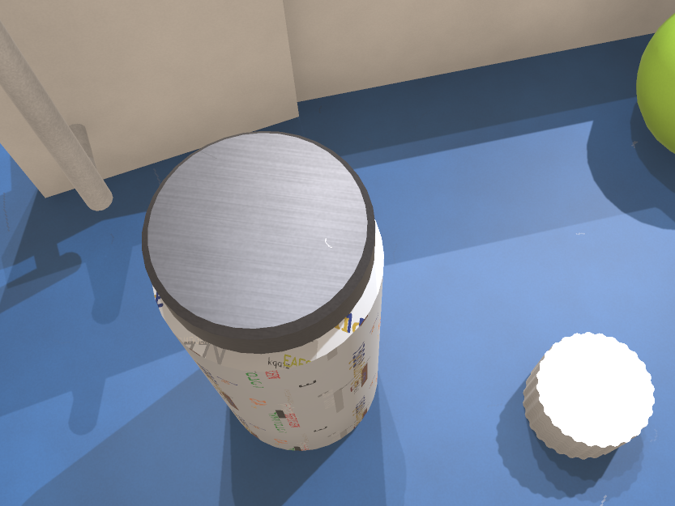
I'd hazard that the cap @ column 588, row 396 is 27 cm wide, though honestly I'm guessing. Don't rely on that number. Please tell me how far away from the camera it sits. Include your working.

Actual size ≈ 4.3 cm
Edge pixels: (543, 356), (632, 437)
Size in pixels = √((632 - 543)² + (437 - 356)²) = 120 px
Focal length ≈ 720 px
Distance = focal length × actual size / size in pixels = 720 × 4.3 / 120 = 25.8 cm
